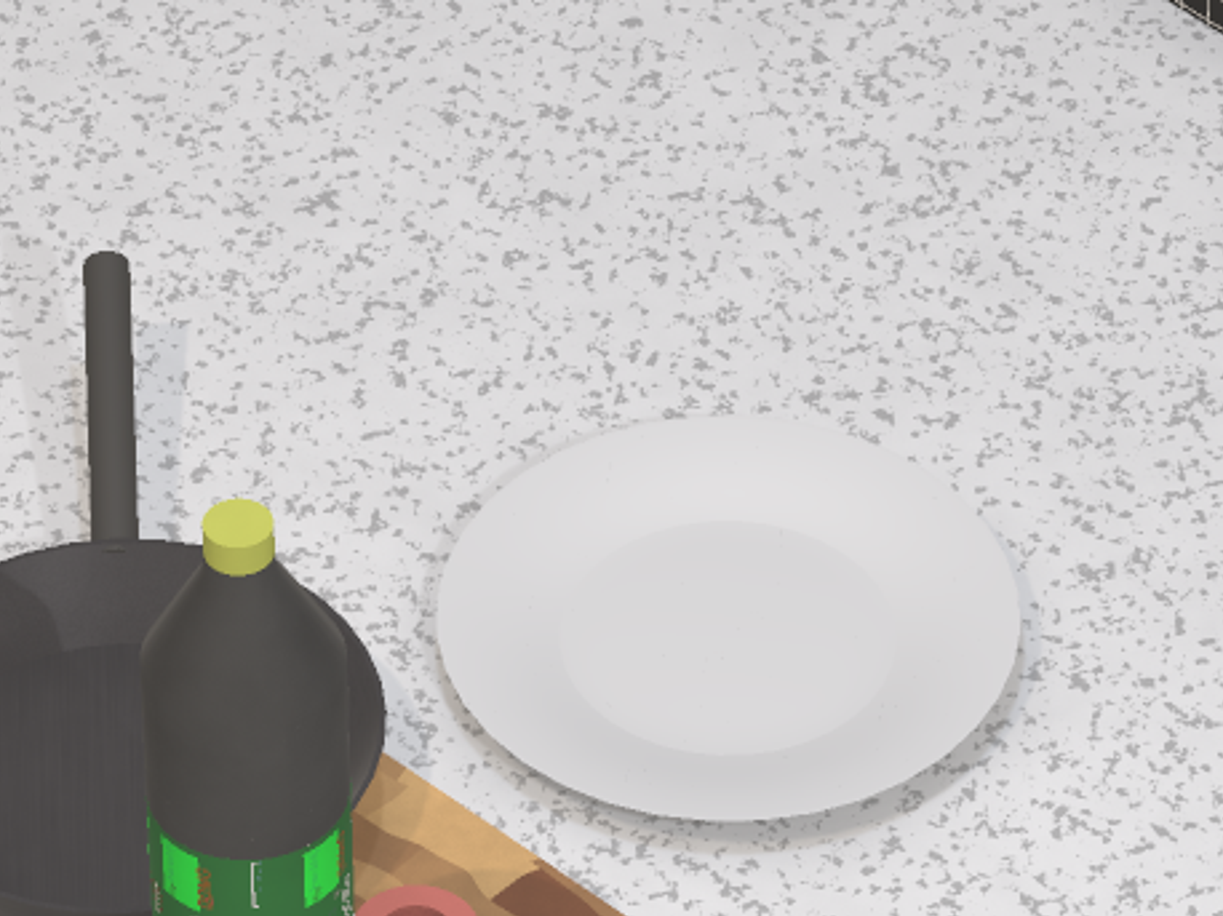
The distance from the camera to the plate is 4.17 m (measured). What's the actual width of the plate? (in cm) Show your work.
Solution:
Depth ≈ 417.0 cm (your figure)
Edges: (436, 618), (1018, 618)
Size in pixels = 1018 − 436 = 582 px
Focal length ≈ 9530 px
Actual size = depth × size in pixels / focal length = 417.0 × 582 / 9530 = 25.5 cm
